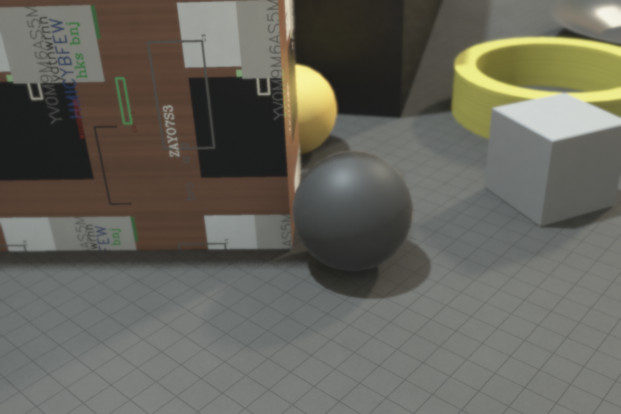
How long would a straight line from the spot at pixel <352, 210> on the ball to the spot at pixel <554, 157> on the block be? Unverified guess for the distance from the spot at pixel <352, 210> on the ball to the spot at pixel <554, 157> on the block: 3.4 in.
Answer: 3.2 in
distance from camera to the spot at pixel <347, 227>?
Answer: 8.4 in
